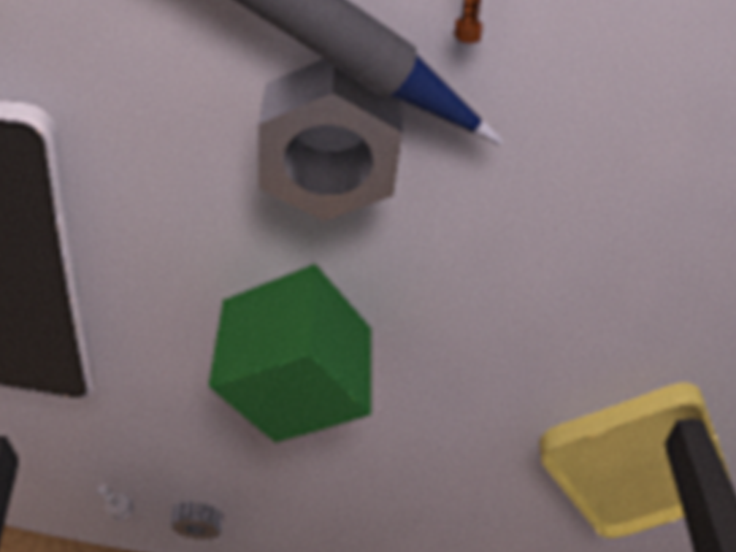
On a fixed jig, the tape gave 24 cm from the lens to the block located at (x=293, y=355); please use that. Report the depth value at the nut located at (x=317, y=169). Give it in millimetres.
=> 224 millimetres
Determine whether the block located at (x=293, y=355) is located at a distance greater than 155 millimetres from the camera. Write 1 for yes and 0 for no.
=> 1
